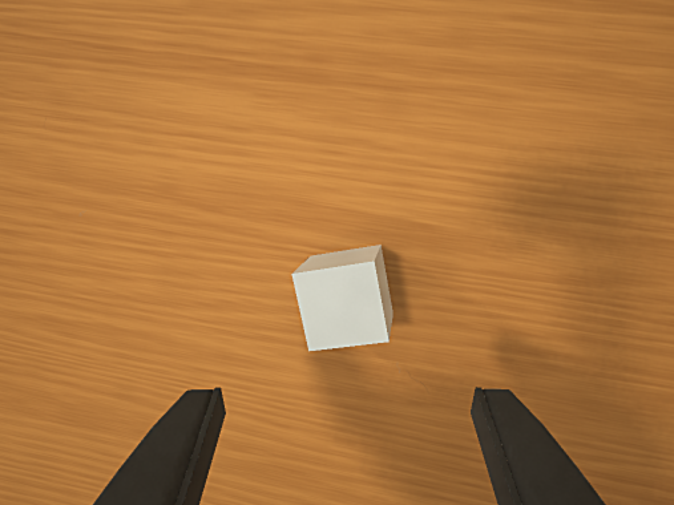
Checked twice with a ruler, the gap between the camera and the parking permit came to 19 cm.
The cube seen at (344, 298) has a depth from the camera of 15 cm.
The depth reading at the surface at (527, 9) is 14 cm.
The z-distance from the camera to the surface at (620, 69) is 14 cm.
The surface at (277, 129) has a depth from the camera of 17 cm.
